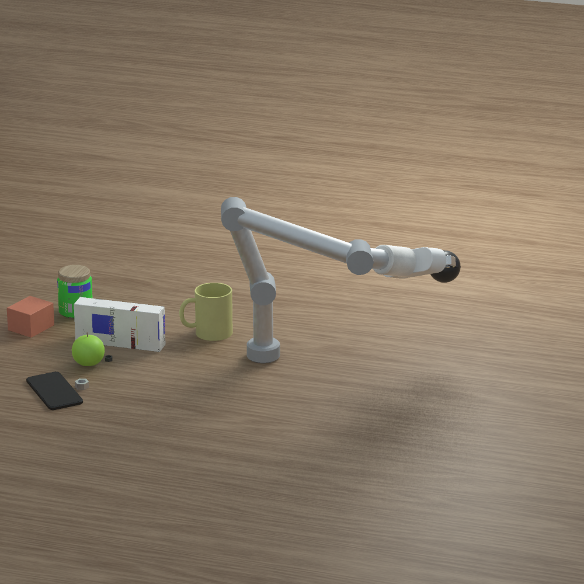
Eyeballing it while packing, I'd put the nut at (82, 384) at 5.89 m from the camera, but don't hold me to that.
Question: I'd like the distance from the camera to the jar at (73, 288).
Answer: around 5.04 m

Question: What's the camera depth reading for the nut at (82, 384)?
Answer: around 4.75 m

